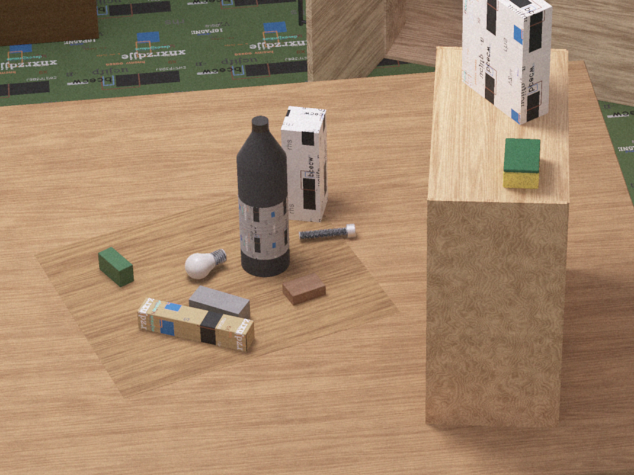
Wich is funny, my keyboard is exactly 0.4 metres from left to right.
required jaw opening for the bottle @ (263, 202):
0.09 metres.
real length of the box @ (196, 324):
0.21 metres.
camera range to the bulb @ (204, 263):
4.84 metres.
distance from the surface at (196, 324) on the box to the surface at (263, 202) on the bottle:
0.25 metres.
